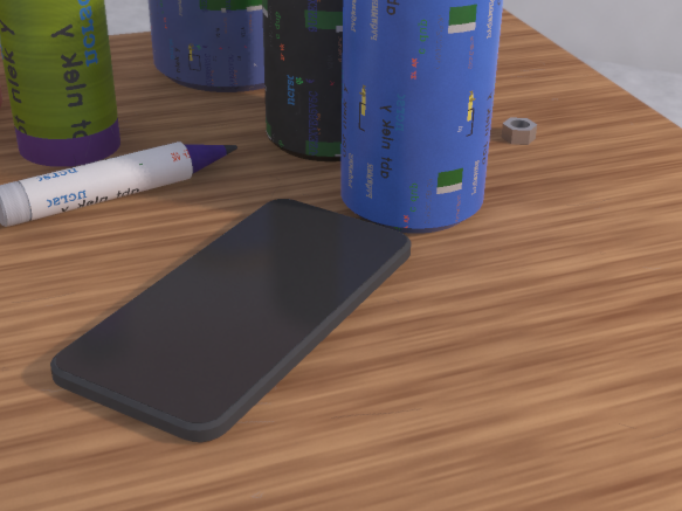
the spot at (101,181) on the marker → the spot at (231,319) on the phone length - 0.123 metres
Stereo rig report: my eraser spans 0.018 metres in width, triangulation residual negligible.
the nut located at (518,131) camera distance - 0.557 metres
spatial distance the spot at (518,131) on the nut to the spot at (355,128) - 0.13 metres
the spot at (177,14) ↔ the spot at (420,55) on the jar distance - 0.211 metres
